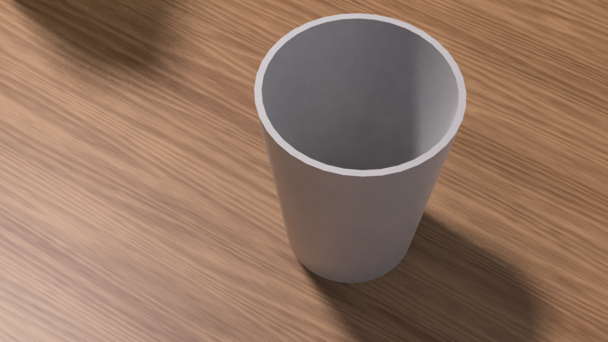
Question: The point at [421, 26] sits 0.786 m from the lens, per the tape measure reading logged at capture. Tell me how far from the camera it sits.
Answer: 0.786 m

